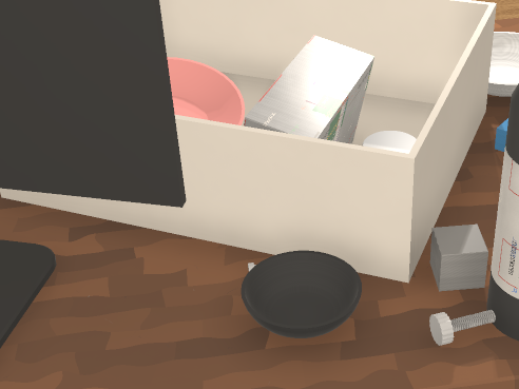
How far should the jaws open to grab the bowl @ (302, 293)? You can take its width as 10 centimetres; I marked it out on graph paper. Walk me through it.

Actual size ≈ 10.0 cm, as given
So the width is 10.0 cm.
